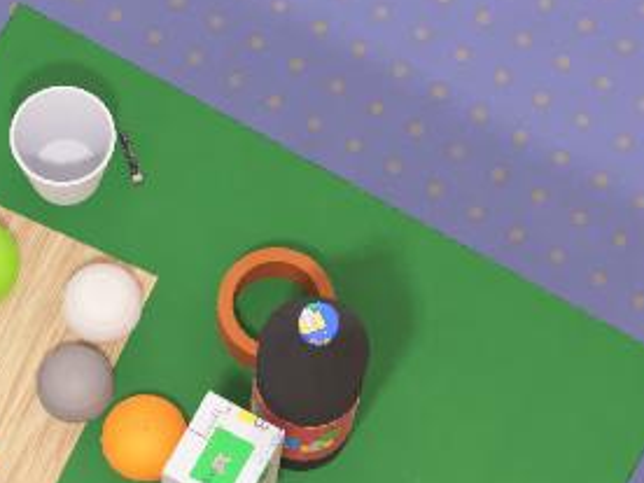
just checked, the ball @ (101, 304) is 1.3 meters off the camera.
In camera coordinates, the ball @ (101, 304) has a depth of 1.3 meters.
